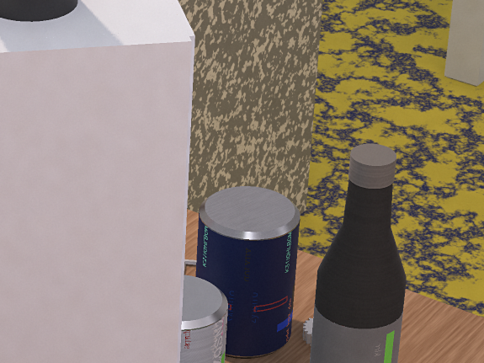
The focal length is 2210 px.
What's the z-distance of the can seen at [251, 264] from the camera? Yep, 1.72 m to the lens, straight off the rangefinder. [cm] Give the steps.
Distance from the camera ≈ 172.0 cm, as given
So the depth is 172.0 cm.
